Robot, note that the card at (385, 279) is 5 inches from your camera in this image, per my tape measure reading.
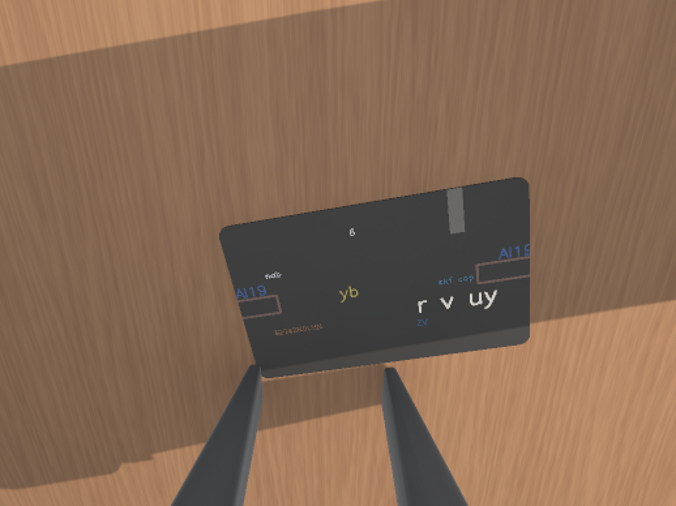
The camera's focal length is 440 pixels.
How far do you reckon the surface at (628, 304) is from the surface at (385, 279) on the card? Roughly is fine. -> about 3 inches
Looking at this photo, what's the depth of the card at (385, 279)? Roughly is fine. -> 5 inches
